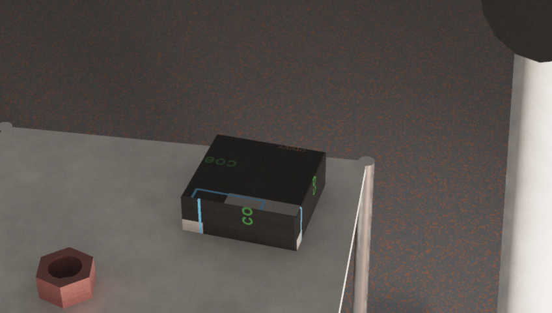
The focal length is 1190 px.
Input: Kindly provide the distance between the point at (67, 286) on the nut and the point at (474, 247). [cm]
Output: Approximately 110.6 centimetres
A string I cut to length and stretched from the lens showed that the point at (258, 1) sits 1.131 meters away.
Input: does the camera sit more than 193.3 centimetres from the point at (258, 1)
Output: No
